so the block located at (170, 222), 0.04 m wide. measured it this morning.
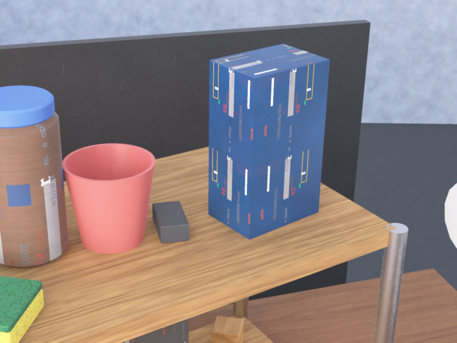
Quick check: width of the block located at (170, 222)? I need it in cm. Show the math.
Real size: about 4.0 cm (as stated)
So the width is 4.0 cm.
